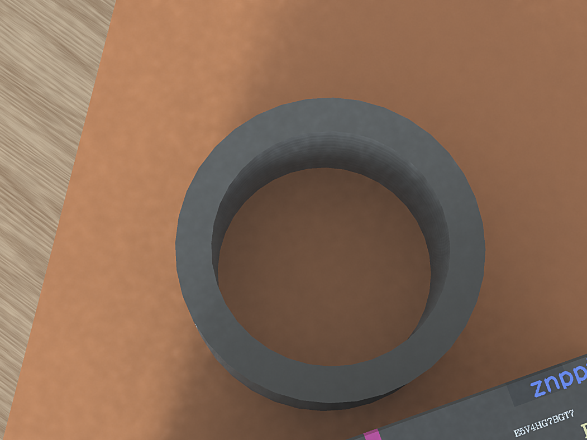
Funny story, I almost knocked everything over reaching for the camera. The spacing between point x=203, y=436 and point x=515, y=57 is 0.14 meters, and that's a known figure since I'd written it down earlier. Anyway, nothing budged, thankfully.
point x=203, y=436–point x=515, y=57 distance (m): 0.14
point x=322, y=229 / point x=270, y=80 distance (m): 0.05
